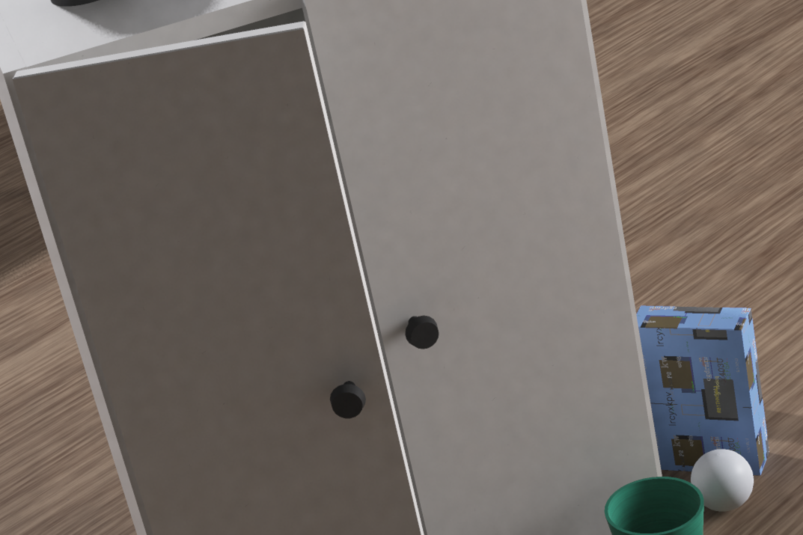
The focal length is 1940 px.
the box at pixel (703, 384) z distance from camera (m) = 1.79
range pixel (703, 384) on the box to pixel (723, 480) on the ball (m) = 0.09
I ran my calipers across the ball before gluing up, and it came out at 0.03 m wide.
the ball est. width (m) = 0.03
